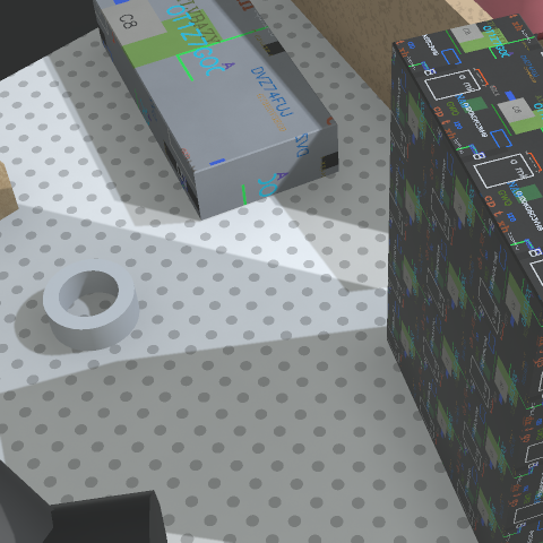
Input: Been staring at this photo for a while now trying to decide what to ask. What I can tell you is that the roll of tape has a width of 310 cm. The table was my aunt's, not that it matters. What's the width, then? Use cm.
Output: That 310 cm doesn't fit this picture. I'd estimate 4.7 cm.
